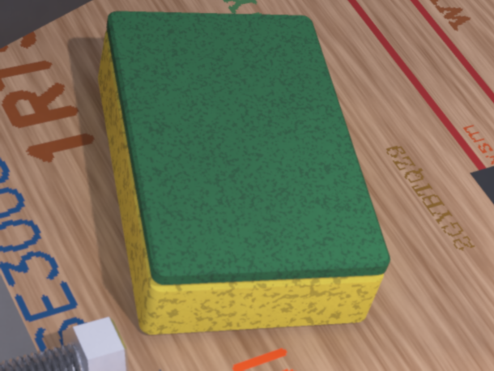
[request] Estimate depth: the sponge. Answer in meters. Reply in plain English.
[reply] That's 0.379 m.
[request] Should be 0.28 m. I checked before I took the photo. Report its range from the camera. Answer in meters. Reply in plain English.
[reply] 0.28 m, as you mentioned.
